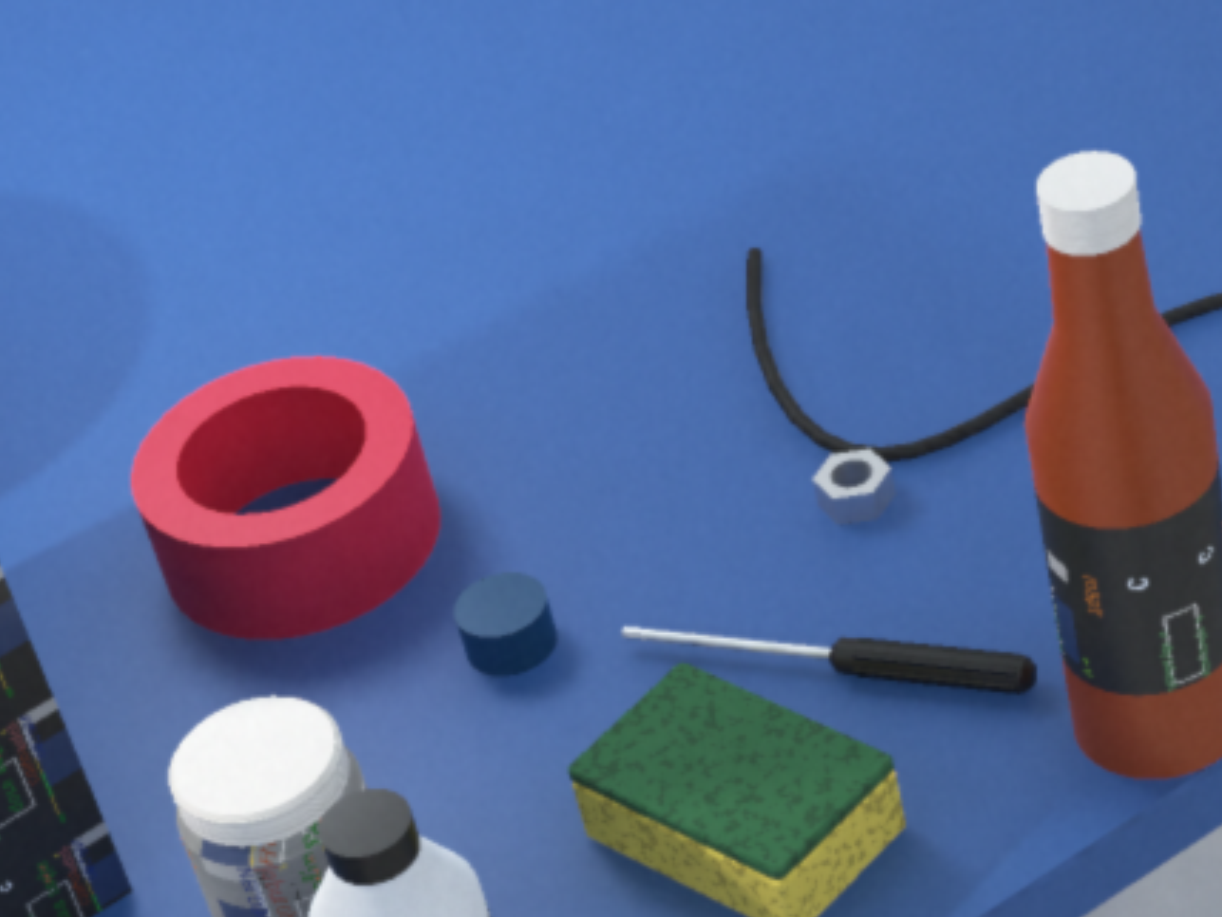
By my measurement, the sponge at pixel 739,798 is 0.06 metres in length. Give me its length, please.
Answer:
0.06 metres
